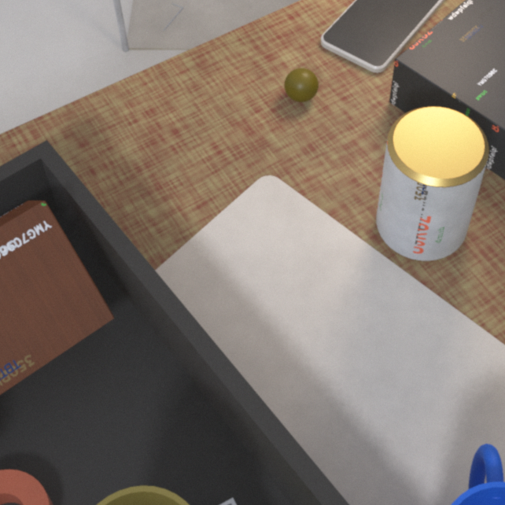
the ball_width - 29 millimeters
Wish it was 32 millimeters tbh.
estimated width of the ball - 29 millimeters
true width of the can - 71 millimeters
